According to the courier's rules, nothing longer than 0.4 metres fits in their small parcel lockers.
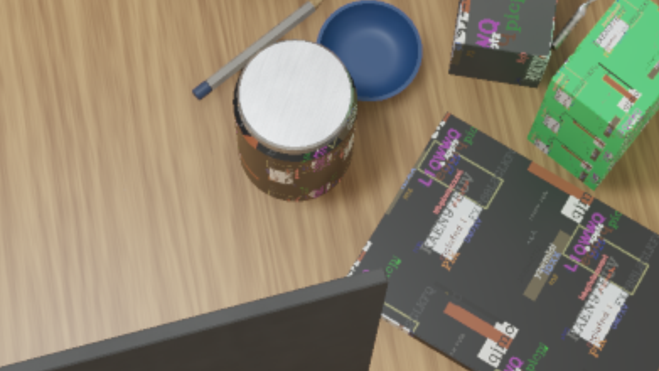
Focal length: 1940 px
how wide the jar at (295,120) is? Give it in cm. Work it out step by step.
Depth: about 133.5 cm
Opposite edges: (235, 120), (354, 120)
Apparent span = 354 - 235 = 119 px
Real span = depth * apparent span / focal length = 133.5 * 119 / 1940 = 8.2 cm
